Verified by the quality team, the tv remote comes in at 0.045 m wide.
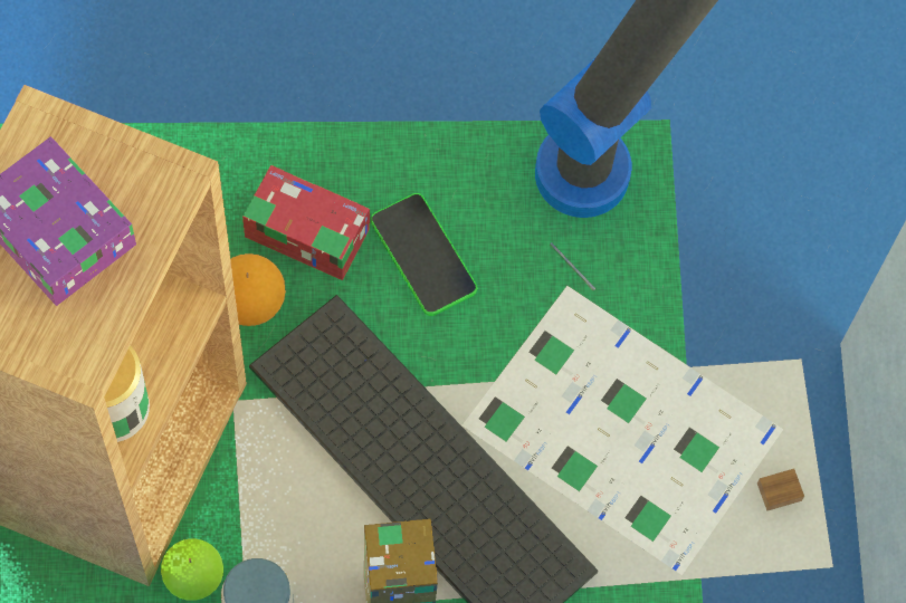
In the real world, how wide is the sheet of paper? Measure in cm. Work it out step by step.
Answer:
Depth: about 267.1 cm
Opposite edges: (572, 501), (672, 355)
Size in the image = sqrt((672 - 572)^2 + (501 - 355)^2) = 177 px
Focal length: about 2370 px
True size = depth * size in the image / focal length = 267.1 * 177 / 2370 = 19.9 cm
